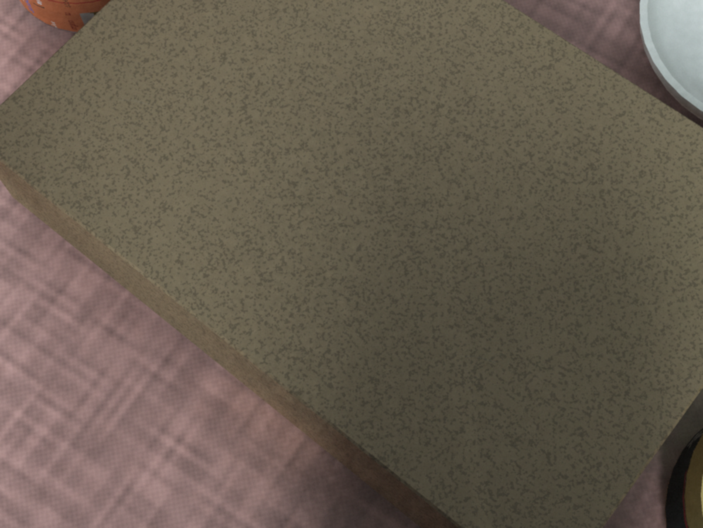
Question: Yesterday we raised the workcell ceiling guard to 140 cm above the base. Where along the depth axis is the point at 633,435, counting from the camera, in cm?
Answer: 34.2

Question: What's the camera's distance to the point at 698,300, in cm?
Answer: 35.8

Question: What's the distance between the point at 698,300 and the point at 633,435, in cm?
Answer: 5.1

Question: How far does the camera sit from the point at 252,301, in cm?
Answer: 36.1

